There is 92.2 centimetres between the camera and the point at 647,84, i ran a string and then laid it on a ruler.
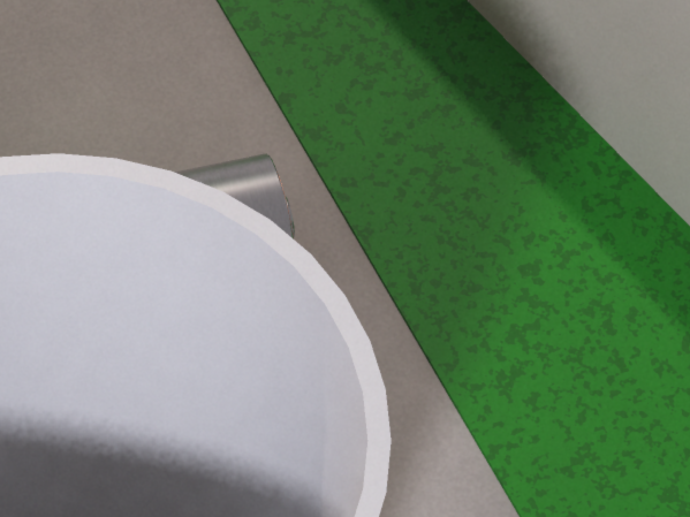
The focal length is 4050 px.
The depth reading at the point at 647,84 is 92.2 centimetres.
